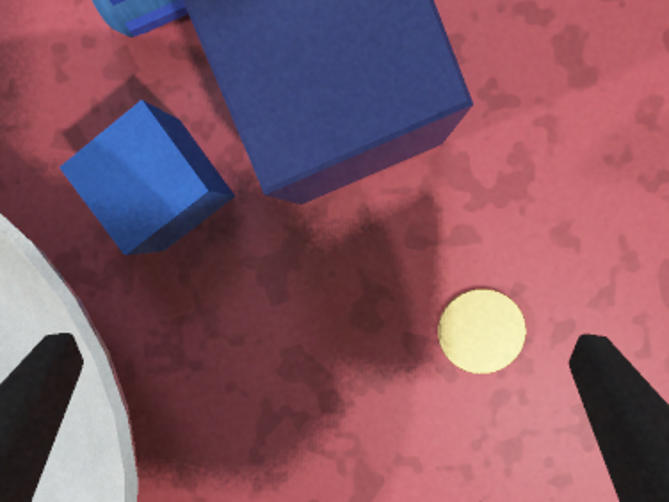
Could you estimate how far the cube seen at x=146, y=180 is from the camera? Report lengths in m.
around 0.141 meters

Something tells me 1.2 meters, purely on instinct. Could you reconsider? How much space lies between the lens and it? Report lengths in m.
around 0.141 meters

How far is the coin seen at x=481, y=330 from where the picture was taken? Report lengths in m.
around 0.16 meters

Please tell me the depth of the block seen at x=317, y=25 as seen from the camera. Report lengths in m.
around 0.108 meters

